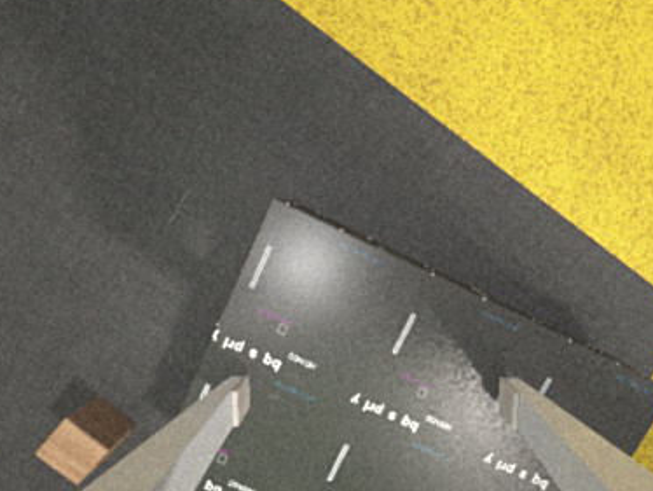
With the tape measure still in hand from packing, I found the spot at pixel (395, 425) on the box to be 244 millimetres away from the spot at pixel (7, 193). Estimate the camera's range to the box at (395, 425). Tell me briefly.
168 millimetres from the camera.
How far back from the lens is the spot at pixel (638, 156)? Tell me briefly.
207 millimetres.
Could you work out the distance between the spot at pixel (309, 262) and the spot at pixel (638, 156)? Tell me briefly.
193 millimetres
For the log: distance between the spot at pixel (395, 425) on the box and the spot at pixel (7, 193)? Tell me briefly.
The stated value is 244 millimetres.
